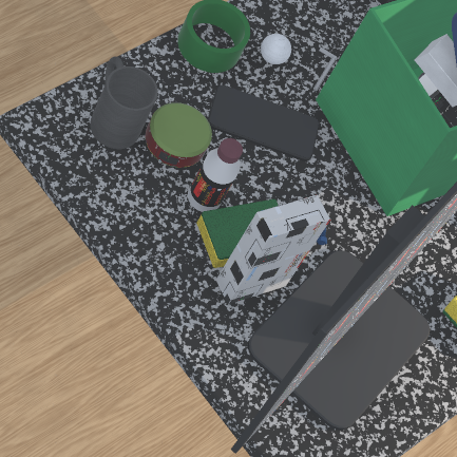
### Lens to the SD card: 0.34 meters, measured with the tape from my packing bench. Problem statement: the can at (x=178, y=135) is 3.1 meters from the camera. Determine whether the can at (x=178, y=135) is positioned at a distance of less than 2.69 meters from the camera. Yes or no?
no

